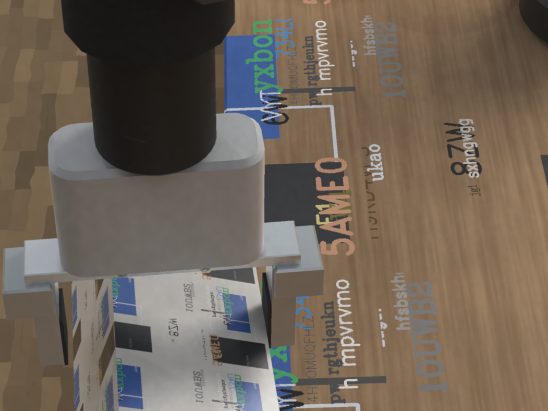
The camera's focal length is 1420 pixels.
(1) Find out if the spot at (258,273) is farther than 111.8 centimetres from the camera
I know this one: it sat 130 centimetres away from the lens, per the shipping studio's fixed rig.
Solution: yes
